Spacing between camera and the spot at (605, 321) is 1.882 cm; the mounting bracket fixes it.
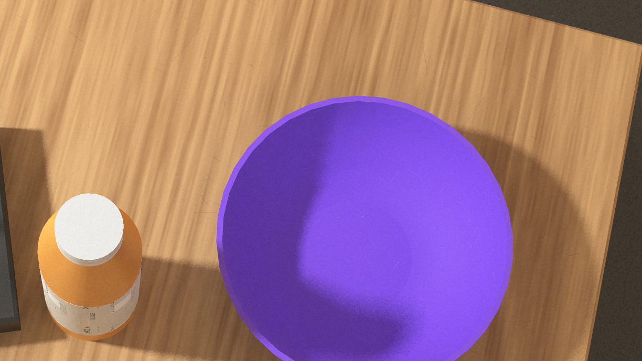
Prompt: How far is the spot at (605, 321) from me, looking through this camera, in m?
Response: Roughly 1.882m. The 1.882 cm figure must have the wrong number or unit.

